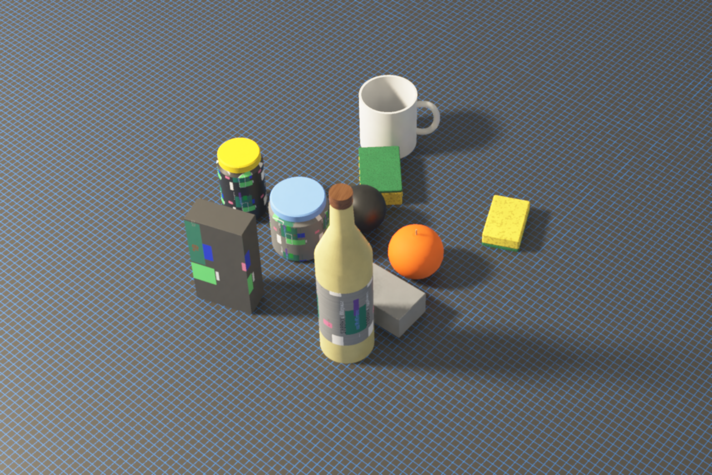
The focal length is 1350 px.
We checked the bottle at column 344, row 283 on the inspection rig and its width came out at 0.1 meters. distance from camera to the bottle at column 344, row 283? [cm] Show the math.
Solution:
True size = 10.0 cm (given)
Endpoints: (316, 274), (372, 272)
Size in pixels = √((372 - 316)² + (274 - 272)²) = 56 px
Distance from the camera = focal length · true size / size in pixels = 1350 · 10.0 / 56 = 241.1 cm
